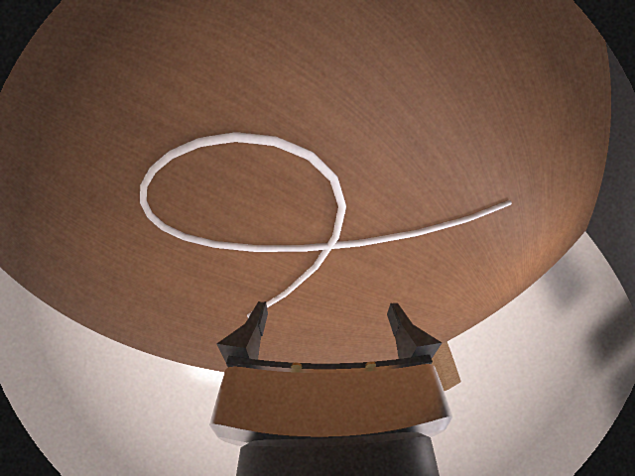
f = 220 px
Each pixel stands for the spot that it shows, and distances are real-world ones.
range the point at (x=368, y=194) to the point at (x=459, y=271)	0.226 m
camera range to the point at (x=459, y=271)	0.279 m
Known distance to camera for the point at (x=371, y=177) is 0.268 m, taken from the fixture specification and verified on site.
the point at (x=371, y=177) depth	0.268 m
